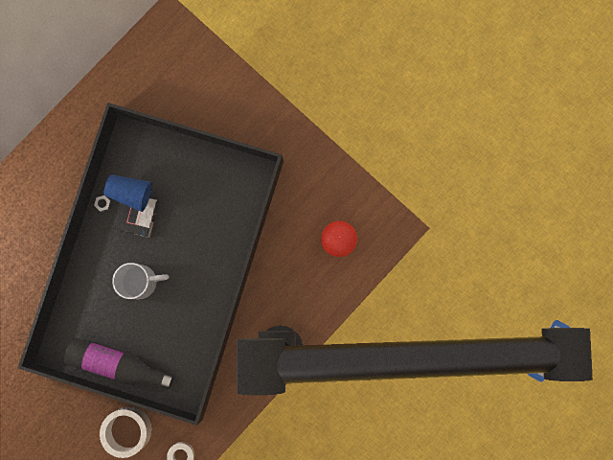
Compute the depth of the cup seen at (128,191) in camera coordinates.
158.3 cm.
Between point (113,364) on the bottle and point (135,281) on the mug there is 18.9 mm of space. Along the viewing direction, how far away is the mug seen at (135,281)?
165.5 cm.
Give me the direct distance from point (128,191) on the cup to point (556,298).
144.3 cm.
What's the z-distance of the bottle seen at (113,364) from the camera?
158.2 cm.
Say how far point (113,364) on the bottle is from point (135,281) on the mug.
I think there's been a mix-up: it looks like 18.9 cm, not 18.9 mm.
